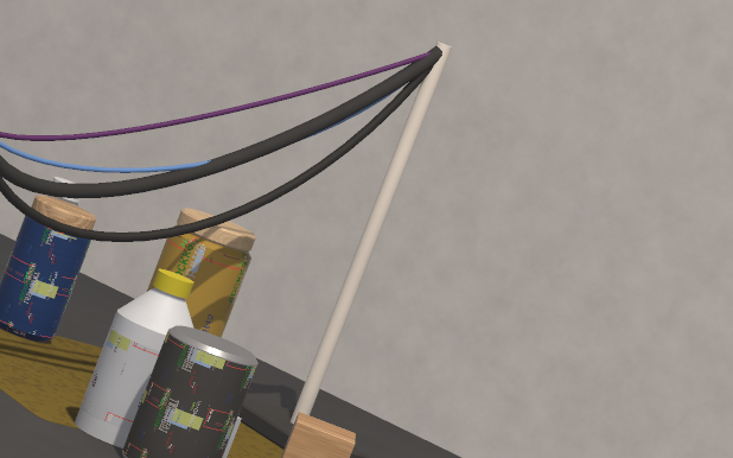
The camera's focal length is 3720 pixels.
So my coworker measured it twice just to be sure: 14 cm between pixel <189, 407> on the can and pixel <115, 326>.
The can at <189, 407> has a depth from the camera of 333 cm.
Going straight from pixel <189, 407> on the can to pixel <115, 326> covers 14 cm.
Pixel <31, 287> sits 378 cm from the camera.
